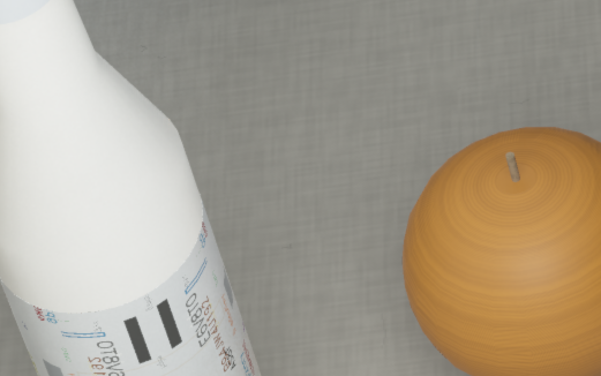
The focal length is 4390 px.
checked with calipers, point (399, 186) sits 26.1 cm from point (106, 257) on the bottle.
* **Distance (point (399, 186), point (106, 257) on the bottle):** 26.1 cm
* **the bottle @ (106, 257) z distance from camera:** 155.4 cm
